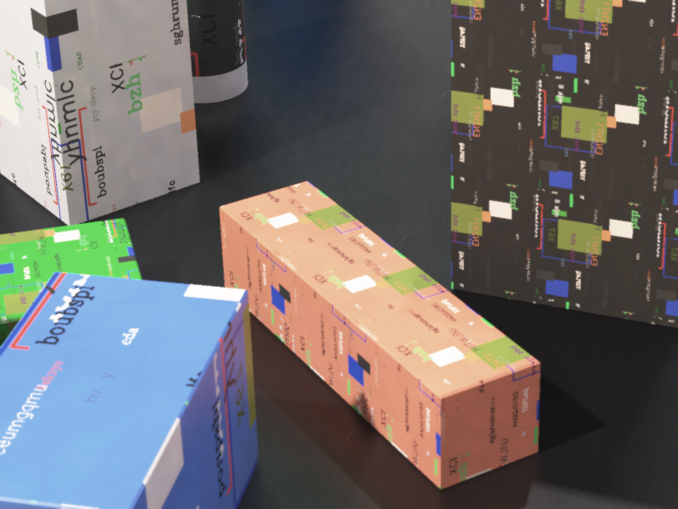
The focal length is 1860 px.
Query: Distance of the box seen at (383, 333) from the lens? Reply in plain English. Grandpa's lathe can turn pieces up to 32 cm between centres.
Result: 68.8 cm.
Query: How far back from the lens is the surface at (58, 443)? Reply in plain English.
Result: Roughly 57.4 cm.
